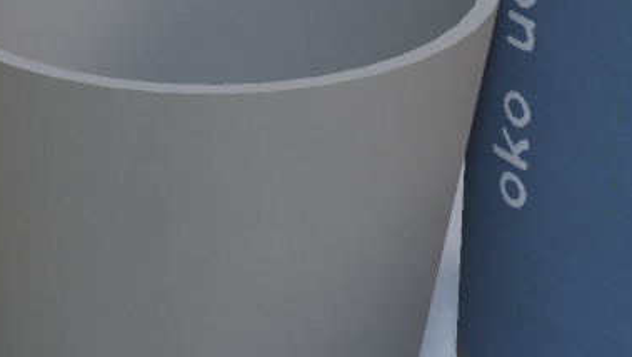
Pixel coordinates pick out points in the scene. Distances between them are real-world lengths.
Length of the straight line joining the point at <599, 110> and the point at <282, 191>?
5.9 cm
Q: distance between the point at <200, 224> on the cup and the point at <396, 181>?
3 cm
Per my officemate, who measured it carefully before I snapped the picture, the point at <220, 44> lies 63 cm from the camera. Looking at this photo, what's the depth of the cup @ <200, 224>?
55.8 cm
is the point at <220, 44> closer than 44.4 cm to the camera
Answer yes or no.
no
